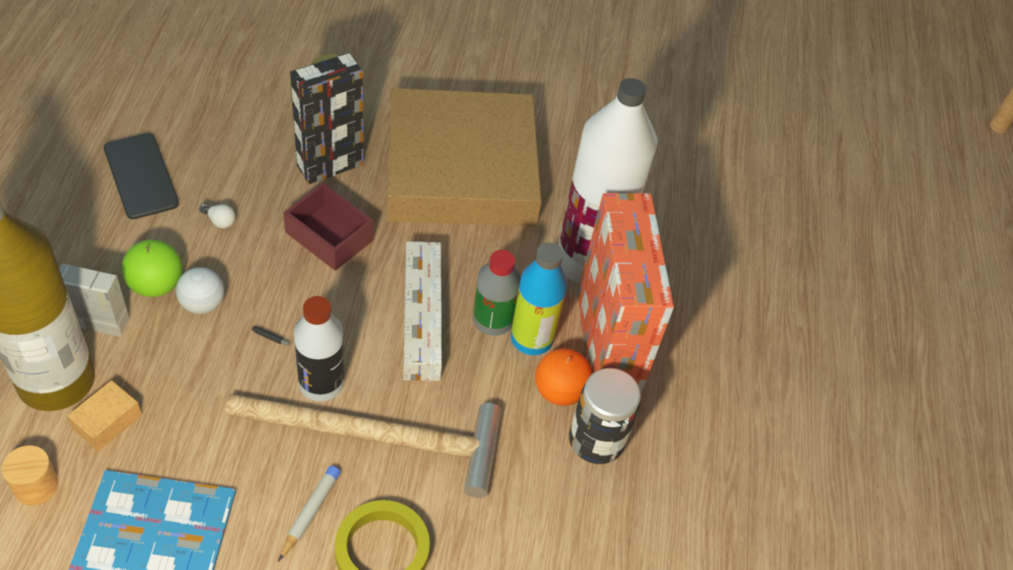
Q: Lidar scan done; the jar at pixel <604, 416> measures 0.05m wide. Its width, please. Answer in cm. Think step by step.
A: Real span = 5.0 cm (as stated)
There's nothing to calculate: the width is 5.0 cm.
